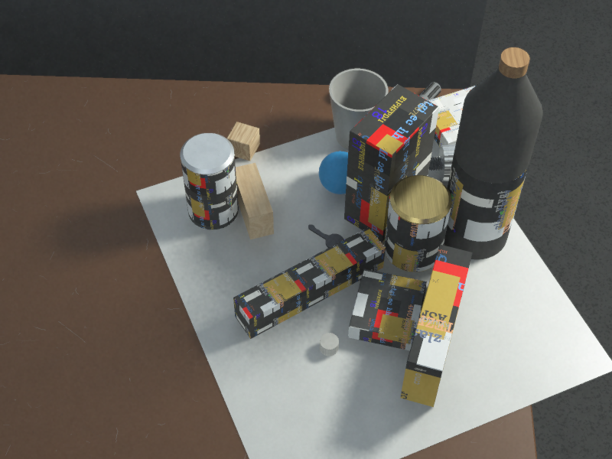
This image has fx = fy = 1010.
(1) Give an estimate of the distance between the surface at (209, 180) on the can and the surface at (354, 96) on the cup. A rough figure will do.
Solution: From the surface at (209, 180) on the can to the surface at (354, 96) on the cup it is 27 cm.
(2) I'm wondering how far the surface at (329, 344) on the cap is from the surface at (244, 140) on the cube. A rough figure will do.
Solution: The surface at (244, 140) on the cube and the surface at (329, 344) on the cap are 32 cm apart.
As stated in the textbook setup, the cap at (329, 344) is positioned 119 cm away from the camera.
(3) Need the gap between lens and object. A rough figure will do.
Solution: The scene depth at the cap at (329, 344) is 119 cm.
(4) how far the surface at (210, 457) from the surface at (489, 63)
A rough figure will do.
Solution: Taking depth into account, the surface at (210, 457) and the surface at (489, 63) are 148 cm apart.
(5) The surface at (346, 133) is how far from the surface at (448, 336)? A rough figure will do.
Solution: From the surface at (448, 336) to the surface at (346, 133) it is 36 cm.
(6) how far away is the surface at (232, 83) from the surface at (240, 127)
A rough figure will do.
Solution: A string stretched from the surface at (240, 127) to the surface at (232, 83) would measure 12 cm.
